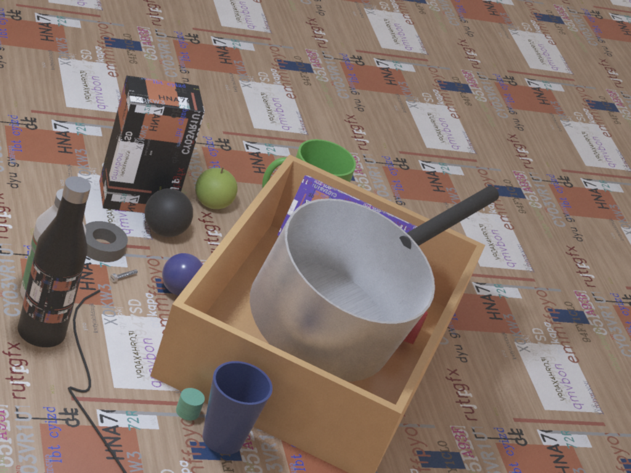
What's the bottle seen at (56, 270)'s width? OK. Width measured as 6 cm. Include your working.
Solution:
True size ≈ 6.0 cm, as given
There's nothing to calculate: the width is 6.0 cm.
